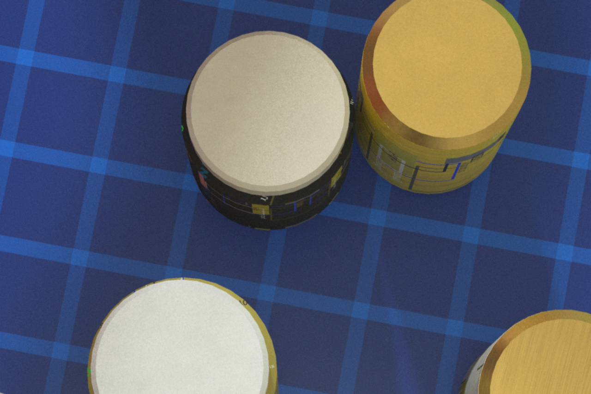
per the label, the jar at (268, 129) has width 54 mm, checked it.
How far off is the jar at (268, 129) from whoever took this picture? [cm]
68.2
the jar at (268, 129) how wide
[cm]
5.4
